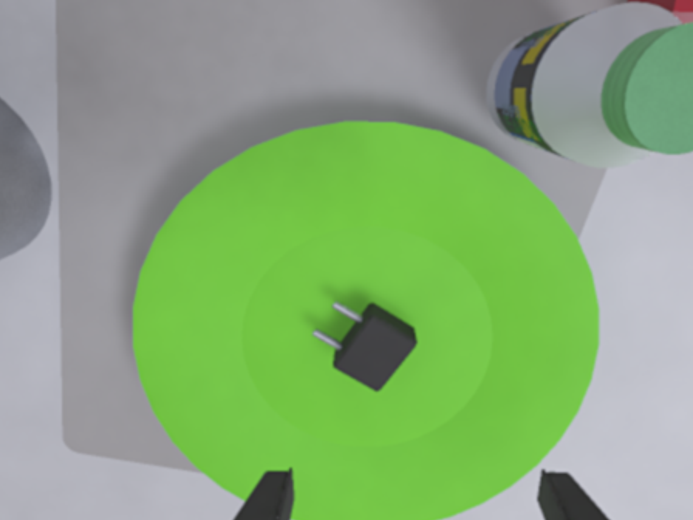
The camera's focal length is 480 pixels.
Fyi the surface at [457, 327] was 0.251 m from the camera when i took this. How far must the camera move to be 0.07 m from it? 0.181 m
